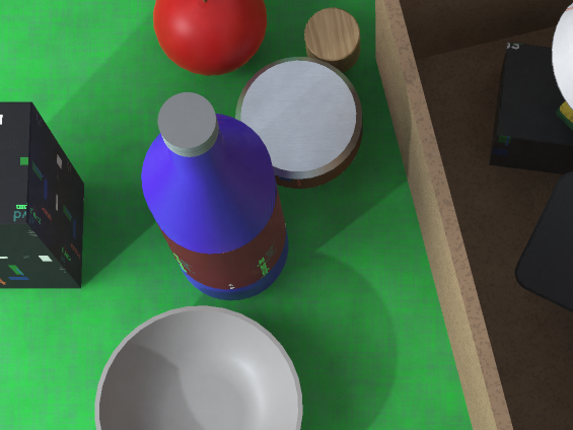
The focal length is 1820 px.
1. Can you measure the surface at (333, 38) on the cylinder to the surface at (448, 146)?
That's roughly 10.8 centimetres.
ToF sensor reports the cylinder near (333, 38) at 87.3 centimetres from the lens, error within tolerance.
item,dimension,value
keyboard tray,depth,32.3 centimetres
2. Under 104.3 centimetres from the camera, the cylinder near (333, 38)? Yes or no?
yes
